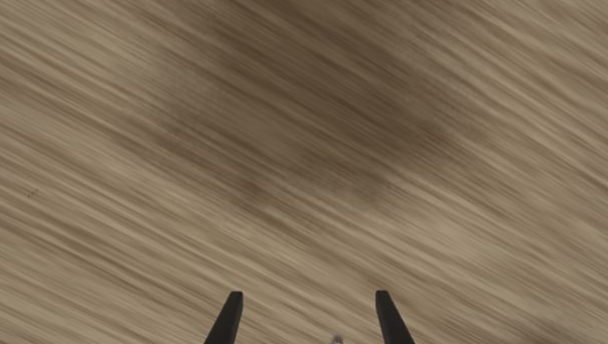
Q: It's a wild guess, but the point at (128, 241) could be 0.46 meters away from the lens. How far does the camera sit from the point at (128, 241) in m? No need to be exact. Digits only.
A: 0.18
